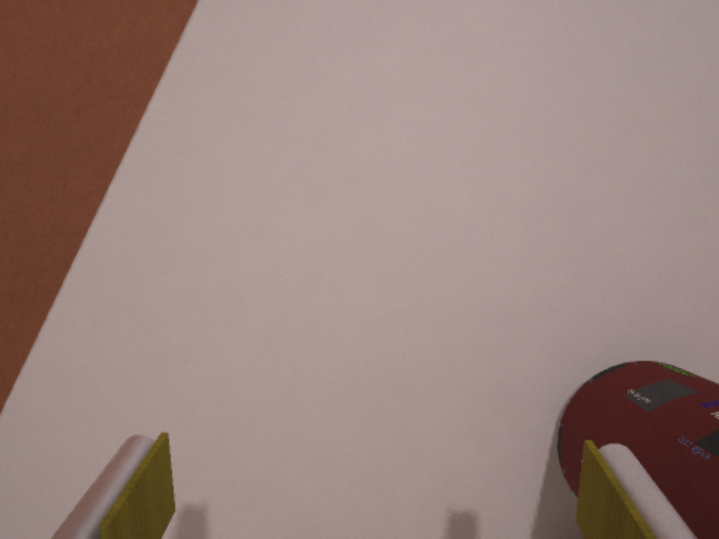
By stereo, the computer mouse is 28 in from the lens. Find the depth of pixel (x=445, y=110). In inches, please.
9.3 in
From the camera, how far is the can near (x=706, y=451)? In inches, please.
5.8 in
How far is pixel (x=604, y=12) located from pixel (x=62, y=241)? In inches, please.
44.6 in
